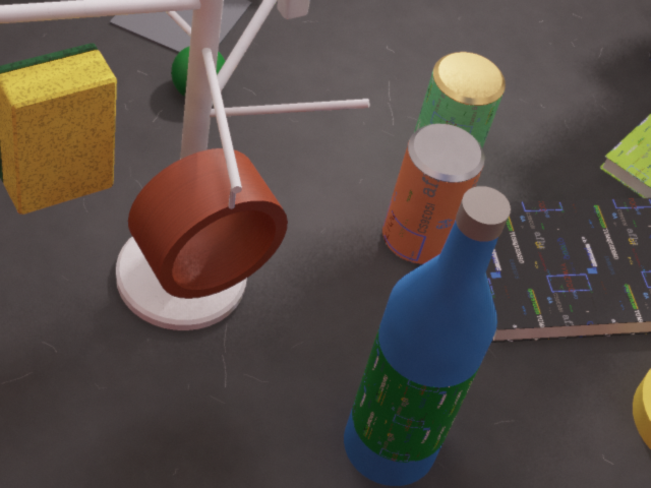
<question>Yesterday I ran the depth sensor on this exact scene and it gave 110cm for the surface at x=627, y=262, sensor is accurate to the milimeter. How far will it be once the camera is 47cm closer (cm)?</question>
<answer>63cm</answer>
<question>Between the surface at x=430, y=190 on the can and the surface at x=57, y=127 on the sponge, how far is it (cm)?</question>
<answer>36cm</answer>
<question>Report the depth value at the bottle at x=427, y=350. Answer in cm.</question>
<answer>79.7cm</answer>
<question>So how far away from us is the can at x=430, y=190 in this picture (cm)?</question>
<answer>100.6cm</answer>
